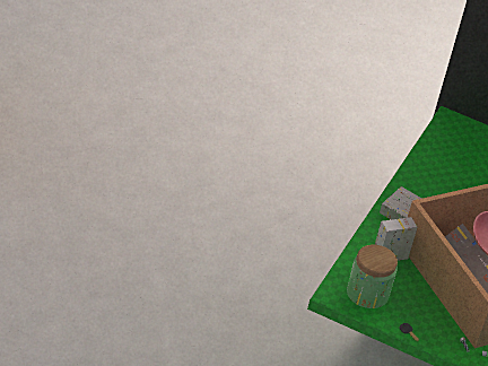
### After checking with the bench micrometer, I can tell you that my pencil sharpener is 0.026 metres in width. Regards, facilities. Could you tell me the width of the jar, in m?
0.08

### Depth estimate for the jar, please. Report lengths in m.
2.76

